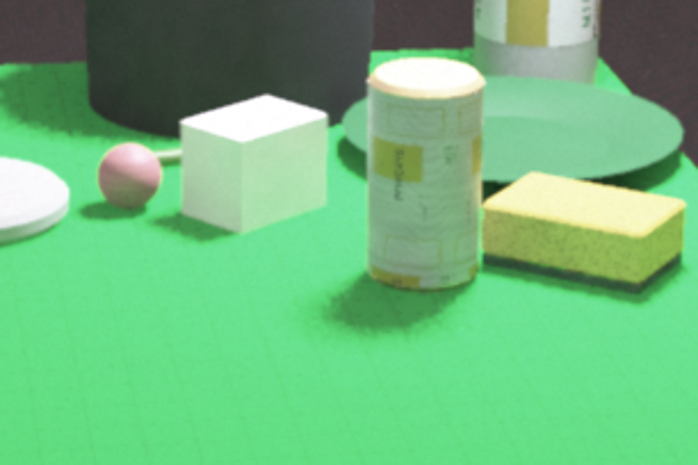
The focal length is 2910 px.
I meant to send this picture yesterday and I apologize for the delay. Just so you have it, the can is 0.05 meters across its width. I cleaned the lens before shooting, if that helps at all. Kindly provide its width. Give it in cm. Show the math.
Real span ≈ 5.0 cm, as given
So the width is 5.0 cm.
